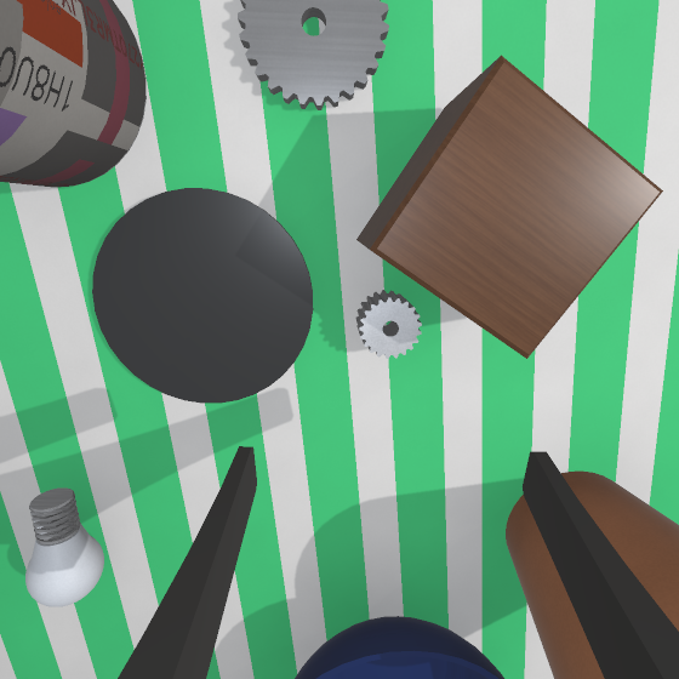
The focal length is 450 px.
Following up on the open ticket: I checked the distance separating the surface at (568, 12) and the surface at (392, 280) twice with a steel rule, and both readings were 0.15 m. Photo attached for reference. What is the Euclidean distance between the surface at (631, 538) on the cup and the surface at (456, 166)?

Approx. 0.189 m

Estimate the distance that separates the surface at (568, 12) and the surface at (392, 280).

0.15 m

